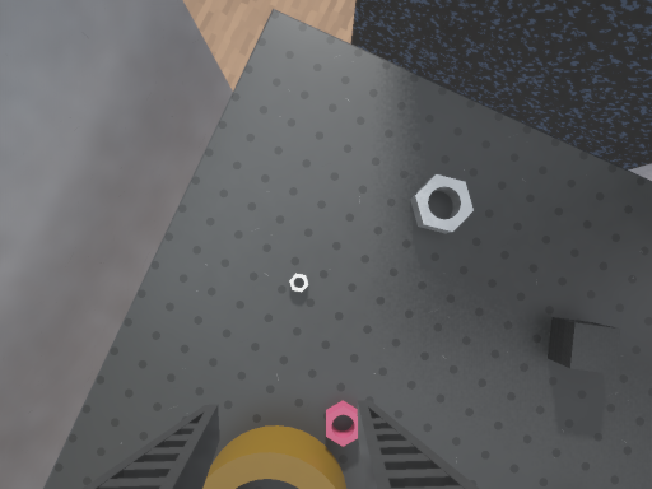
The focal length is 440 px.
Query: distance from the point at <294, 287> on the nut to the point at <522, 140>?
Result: Approx. 213 mm
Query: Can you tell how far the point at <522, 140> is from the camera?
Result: Approx. 350 mm
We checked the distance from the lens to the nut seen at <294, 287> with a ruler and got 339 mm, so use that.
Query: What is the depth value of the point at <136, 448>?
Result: Approx. 341 mm
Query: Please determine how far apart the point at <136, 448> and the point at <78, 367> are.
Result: Approx. 309 mm
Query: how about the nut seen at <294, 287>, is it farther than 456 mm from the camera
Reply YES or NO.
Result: NO
